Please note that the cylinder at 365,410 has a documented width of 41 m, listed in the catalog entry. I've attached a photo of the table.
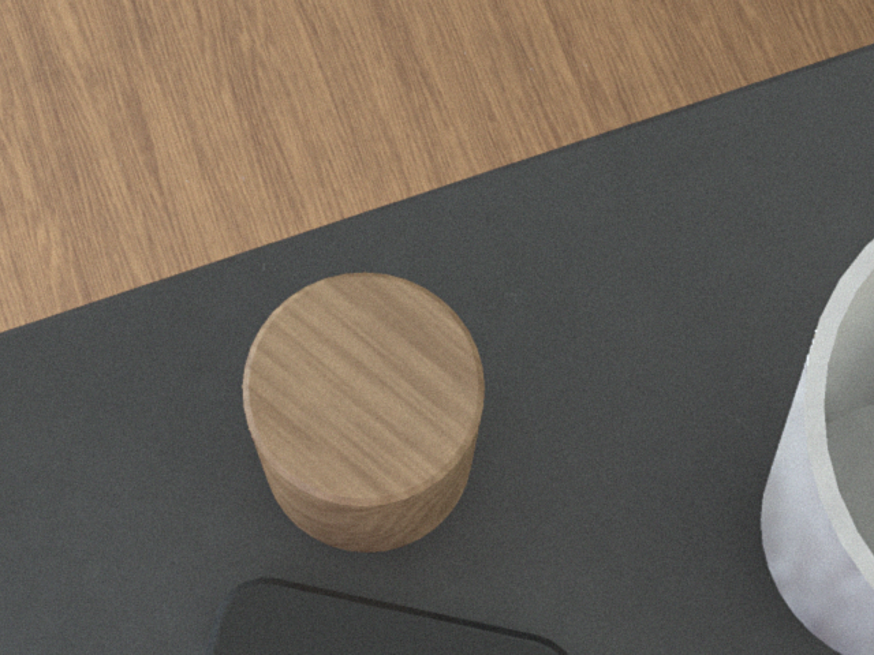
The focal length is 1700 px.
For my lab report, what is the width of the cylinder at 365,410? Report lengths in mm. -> About 41 millimetres, going by the photo. Is 41 m a typo?
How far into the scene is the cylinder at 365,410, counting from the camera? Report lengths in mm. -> 293 millimetres
